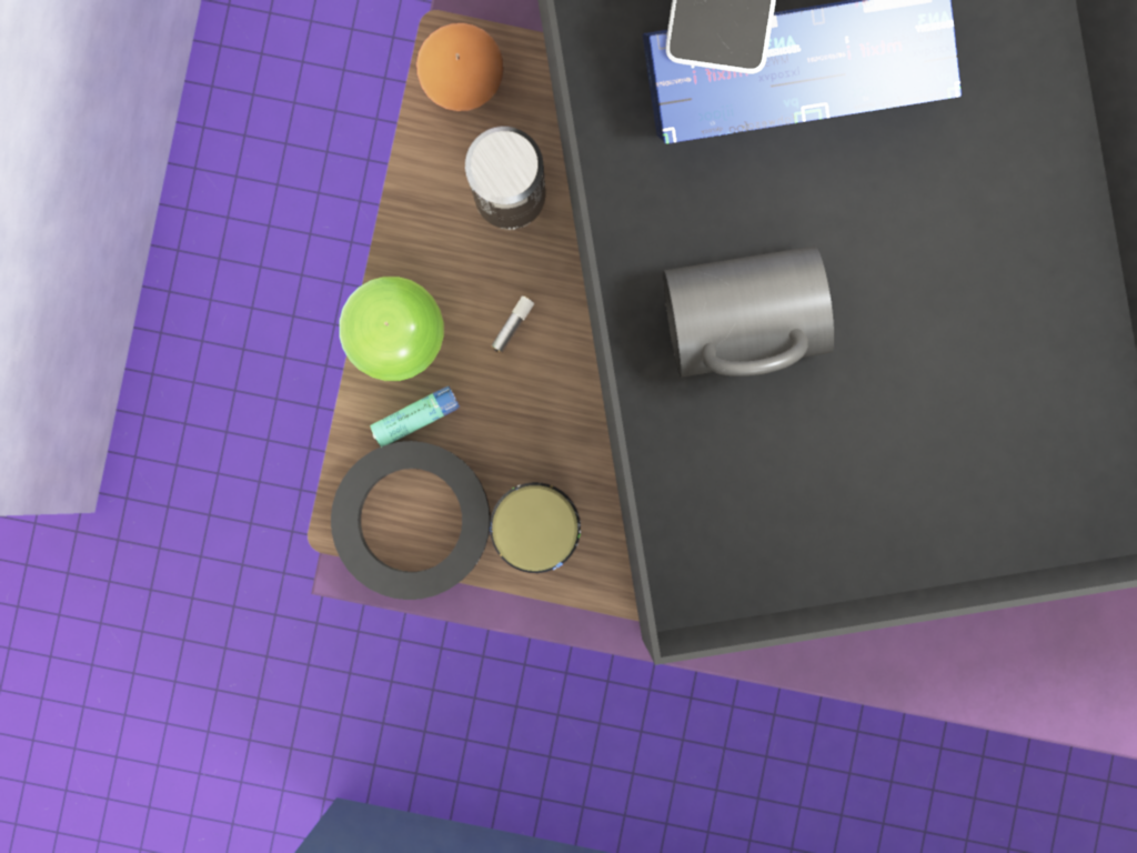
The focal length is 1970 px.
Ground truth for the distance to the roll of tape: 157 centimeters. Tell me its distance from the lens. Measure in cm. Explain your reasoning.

Depth = 157.0 cm (given)
There's nothing to calculate: the depth is 157.0 cm.
